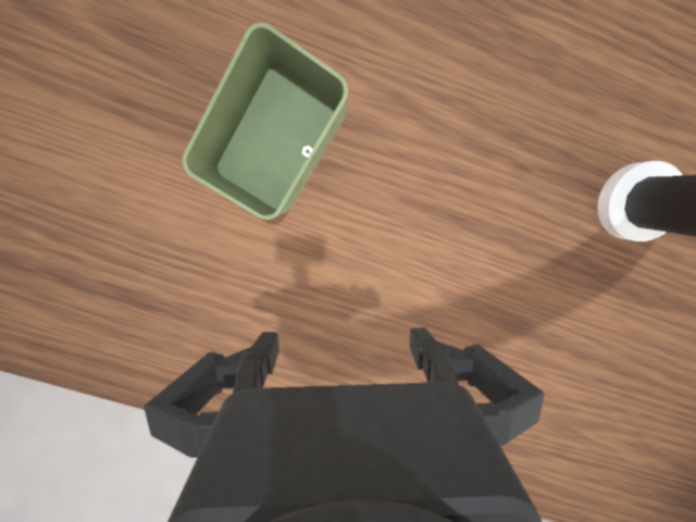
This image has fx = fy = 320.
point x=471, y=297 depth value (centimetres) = 40.7
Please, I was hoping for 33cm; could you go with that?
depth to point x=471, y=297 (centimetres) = 40.7
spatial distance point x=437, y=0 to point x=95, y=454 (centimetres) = 60.3
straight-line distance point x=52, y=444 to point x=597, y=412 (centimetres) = 67
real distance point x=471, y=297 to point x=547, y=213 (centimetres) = 13.3
